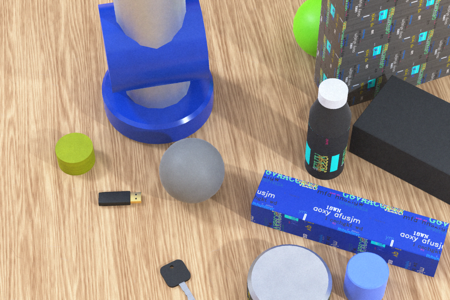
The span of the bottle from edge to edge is 43mm.
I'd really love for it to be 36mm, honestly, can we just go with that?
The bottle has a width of 43mm.
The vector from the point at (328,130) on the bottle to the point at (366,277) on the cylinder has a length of 157mm.
